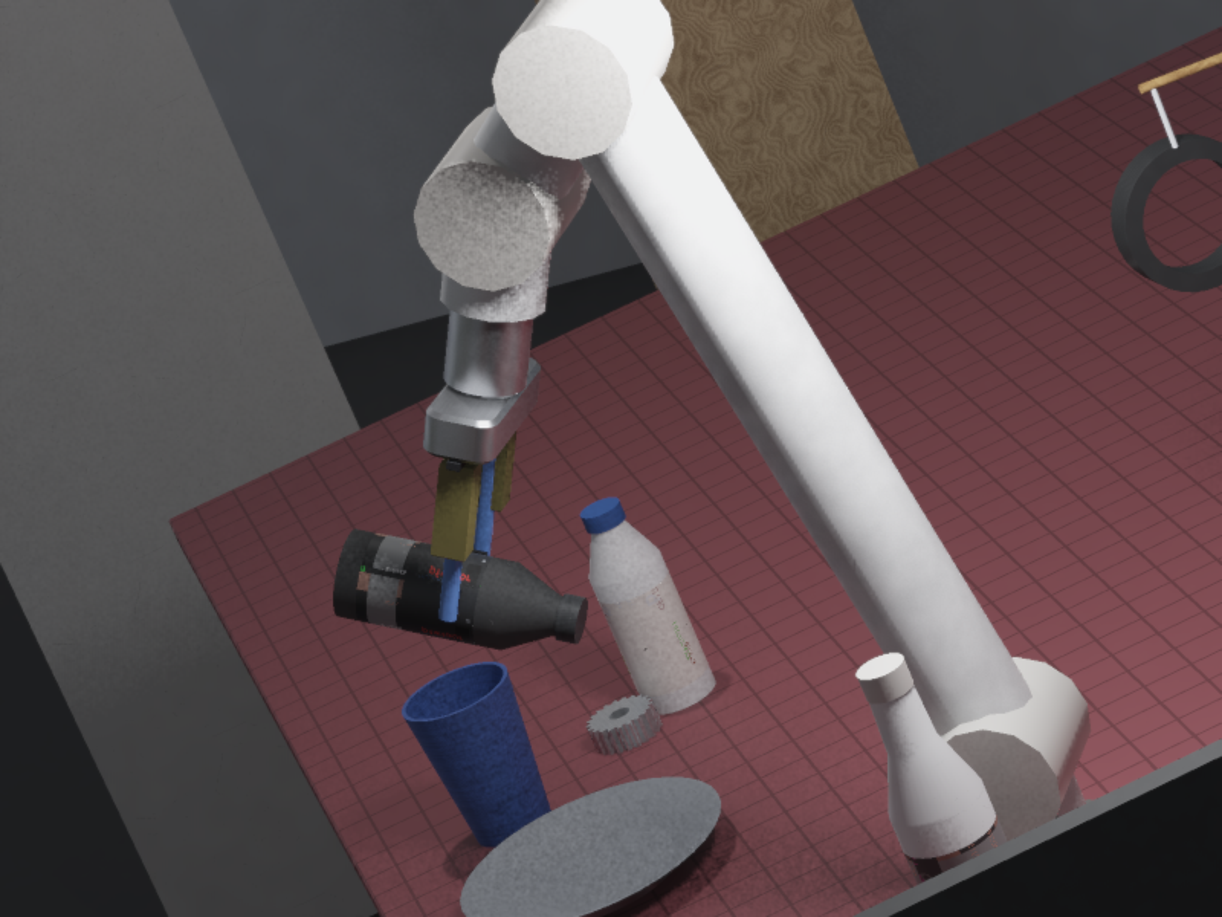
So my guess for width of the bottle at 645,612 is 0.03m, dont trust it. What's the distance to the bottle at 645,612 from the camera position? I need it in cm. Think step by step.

Real size ~ 5.3 cm
Opposite edges: (607, 619), (676, 589)
Size in the image = sqrt((676 - 607)**2 + (619 - 589)**2) = 75 px
Focal length ~ 5670 px
Depth = focal length * real size / size in the image = 5670 * 5.3 / 75 = 400.7 cm
